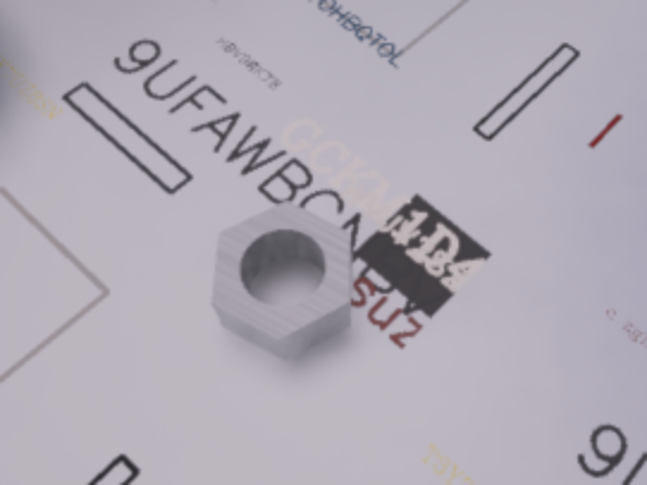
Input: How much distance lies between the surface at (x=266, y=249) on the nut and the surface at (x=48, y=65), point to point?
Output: 3.7 in
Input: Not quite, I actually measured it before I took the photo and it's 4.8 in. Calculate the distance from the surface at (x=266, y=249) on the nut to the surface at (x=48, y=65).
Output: 4.8 in
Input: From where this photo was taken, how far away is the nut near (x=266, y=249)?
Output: 10.7 in
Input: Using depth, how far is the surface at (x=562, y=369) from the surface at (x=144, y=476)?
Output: 5.3 in
